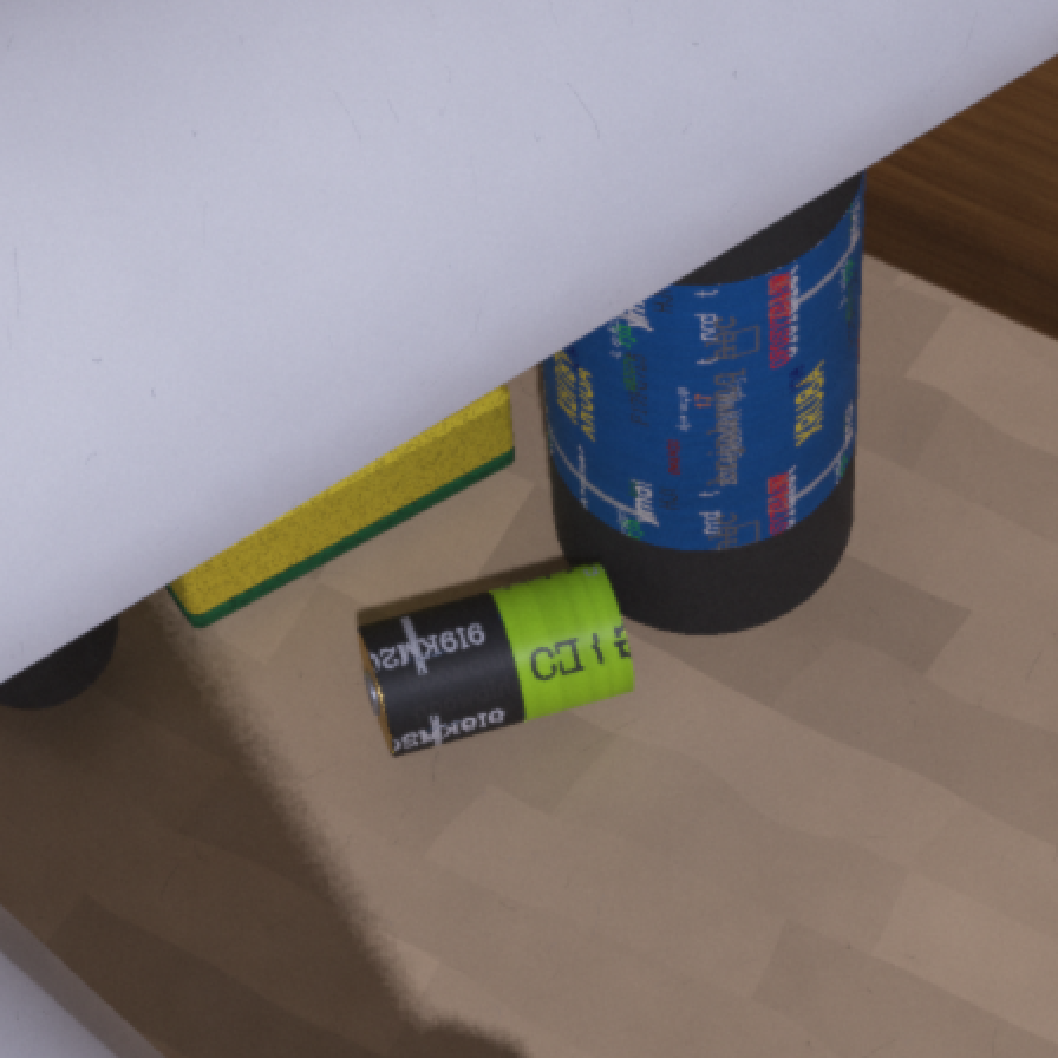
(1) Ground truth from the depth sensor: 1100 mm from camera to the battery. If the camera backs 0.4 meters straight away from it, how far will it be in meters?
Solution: Going by the figure you gave, it's 1.5 meters.
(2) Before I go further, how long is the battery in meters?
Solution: 0.064 meters.
